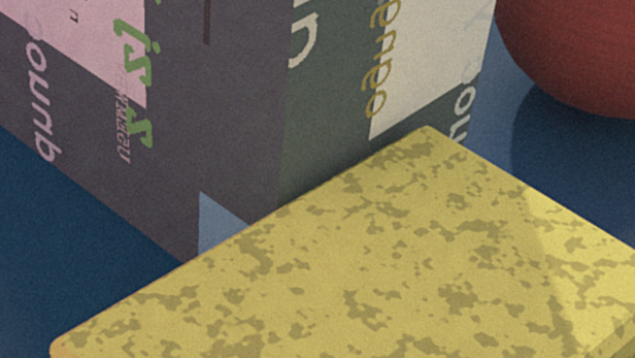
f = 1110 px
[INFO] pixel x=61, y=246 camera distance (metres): 0.227
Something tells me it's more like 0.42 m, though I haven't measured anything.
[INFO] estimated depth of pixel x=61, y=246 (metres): 0.227
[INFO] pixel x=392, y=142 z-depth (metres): 0.215
